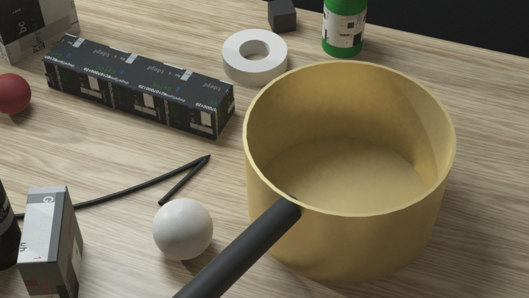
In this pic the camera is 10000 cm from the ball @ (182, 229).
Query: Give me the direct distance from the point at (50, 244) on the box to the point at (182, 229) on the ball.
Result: Straight line: 10.5 cm.
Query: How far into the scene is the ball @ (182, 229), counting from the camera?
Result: 10000 cm can't be right. It looks like about 64.5 cm.
